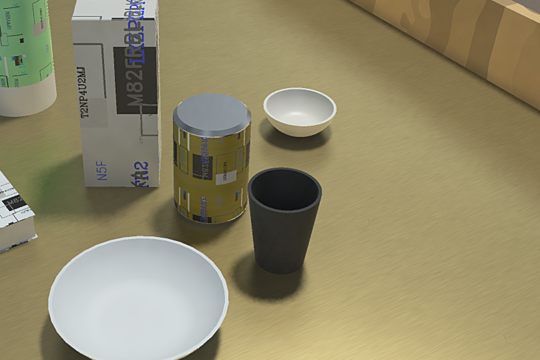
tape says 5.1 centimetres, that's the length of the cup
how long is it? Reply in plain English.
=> 5.1 centimetres.
